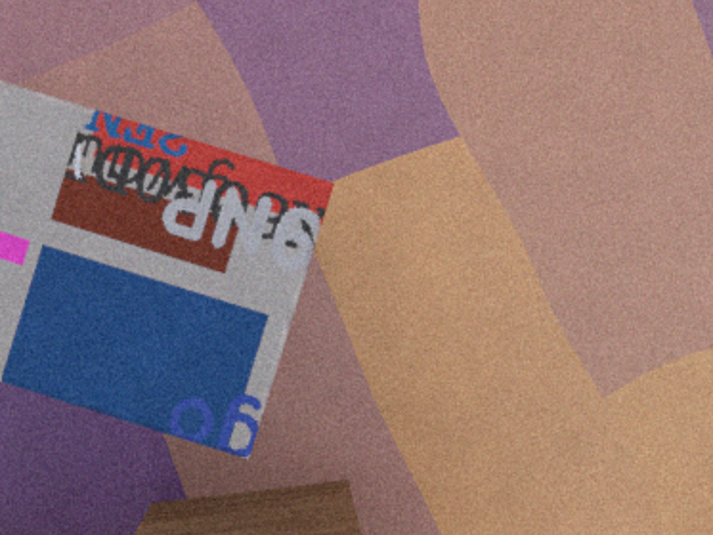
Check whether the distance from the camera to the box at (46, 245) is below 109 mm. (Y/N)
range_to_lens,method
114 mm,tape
N
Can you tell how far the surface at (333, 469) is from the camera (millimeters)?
165 mm
